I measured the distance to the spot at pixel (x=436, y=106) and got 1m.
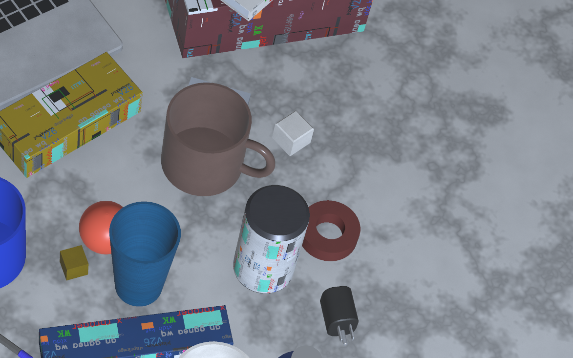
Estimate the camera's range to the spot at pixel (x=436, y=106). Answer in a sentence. It's 1m away.
